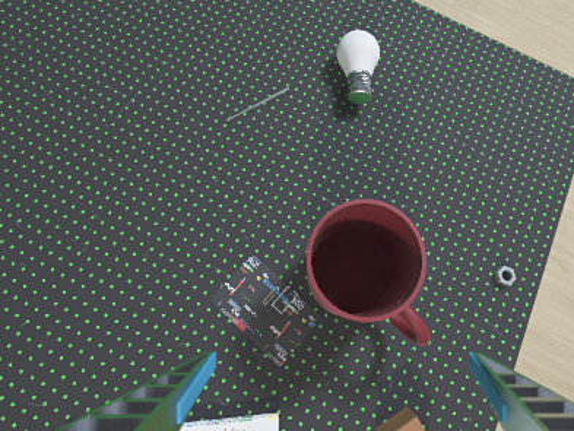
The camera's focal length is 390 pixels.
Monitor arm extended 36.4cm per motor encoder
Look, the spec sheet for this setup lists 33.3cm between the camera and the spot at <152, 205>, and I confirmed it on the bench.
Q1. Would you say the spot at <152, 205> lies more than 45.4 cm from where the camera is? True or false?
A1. false

